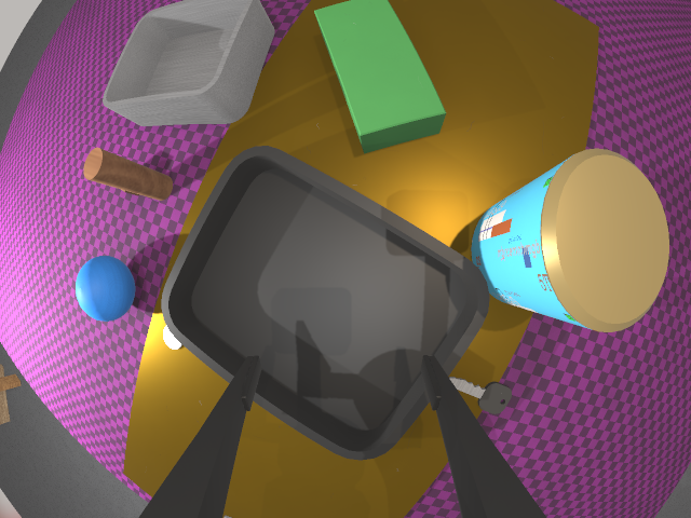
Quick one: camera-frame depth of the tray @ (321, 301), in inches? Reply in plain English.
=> 8.3 inches.
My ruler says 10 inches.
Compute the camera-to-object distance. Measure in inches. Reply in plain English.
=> It's 10 inches away.
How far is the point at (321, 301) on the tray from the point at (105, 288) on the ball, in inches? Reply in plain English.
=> It comes to 8.1 inches.
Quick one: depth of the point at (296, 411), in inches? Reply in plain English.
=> The camera is 9.1 inches from the point at (296, 411).
